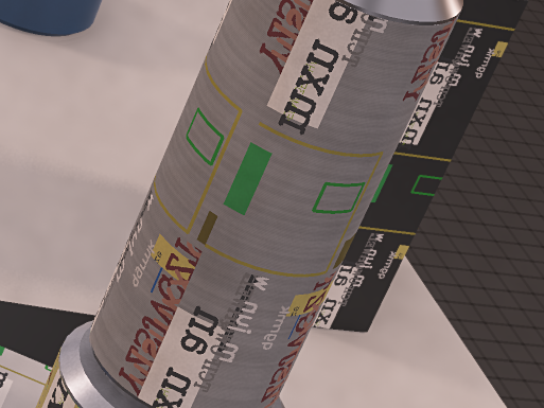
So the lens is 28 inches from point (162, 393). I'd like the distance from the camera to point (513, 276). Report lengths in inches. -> Around 120 inches
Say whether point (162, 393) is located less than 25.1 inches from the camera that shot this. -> No
